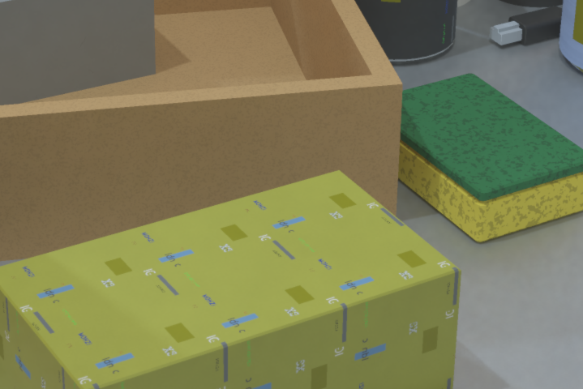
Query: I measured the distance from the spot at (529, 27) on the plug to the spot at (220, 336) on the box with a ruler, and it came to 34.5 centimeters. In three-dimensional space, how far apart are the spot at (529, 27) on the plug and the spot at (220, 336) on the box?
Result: It comes to 34.5 centimeters.
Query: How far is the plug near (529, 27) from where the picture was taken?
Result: Depth: 85.9 centimeters.
